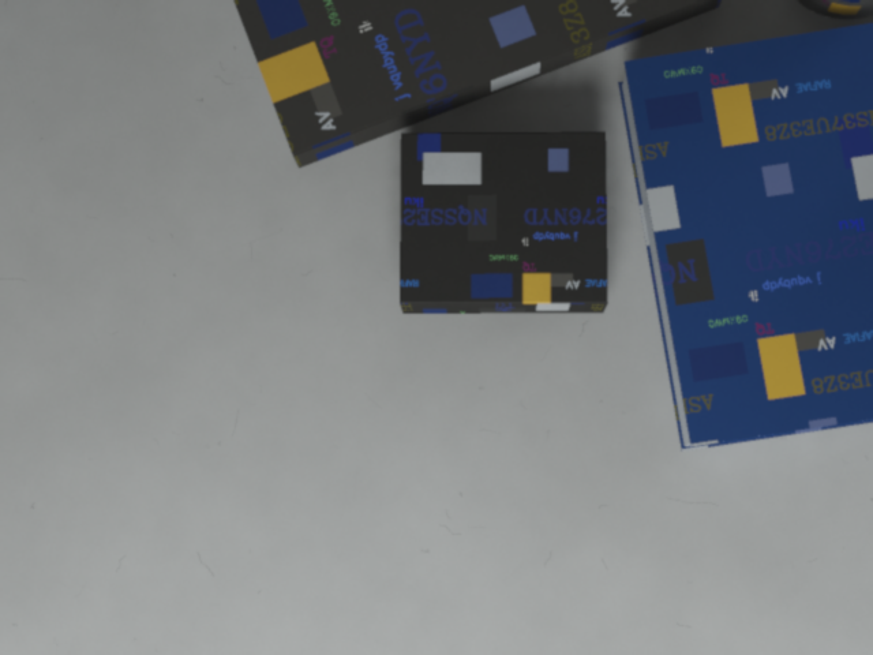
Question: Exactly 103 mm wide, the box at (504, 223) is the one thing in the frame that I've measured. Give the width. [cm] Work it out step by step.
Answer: Physical span ~ 10.3 cm (as stated)
No estimate is needed, so the answer is 10.3 cm.
